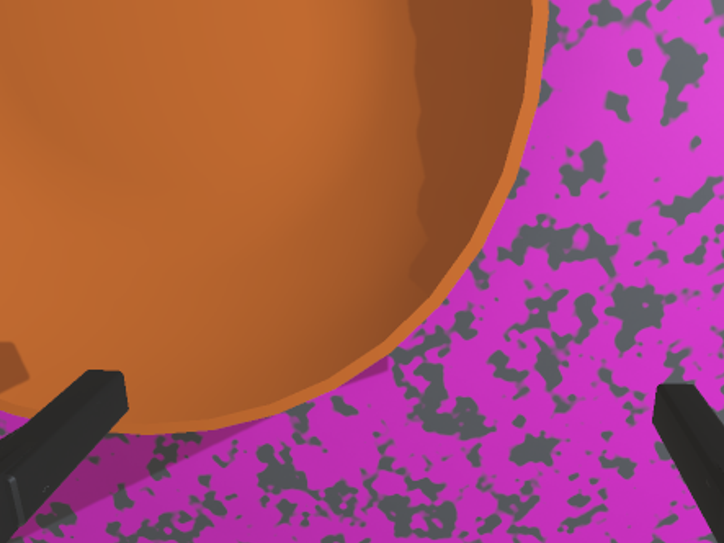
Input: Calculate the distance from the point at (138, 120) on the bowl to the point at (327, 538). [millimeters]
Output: about 139 mm
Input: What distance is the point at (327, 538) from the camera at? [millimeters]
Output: about 210 mm
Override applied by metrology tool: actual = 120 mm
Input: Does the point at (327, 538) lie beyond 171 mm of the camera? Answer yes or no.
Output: no
